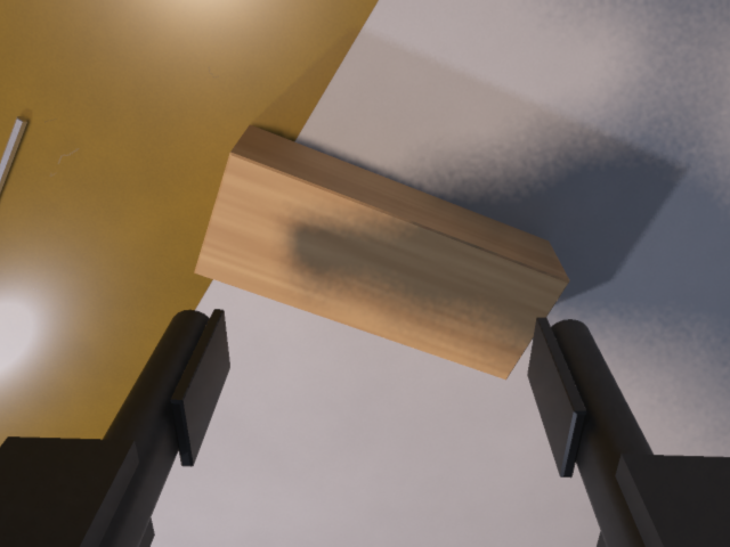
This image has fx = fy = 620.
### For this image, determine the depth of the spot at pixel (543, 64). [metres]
Around 0.196 metres.

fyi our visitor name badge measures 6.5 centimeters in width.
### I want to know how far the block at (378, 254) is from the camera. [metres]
Around 0.196 metres.

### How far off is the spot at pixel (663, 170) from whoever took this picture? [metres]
Around 0.212 metres.

